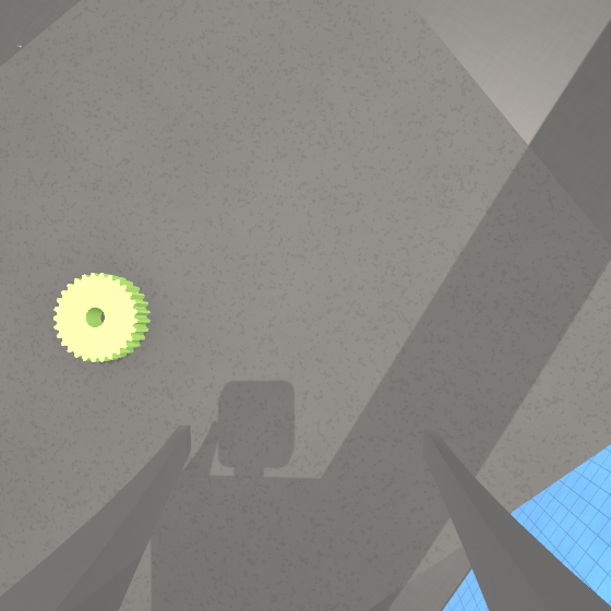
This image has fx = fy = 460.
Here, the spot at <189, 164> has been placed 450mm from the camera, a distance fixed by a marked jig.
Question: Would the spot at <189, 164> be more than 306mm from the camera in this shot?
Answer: yes

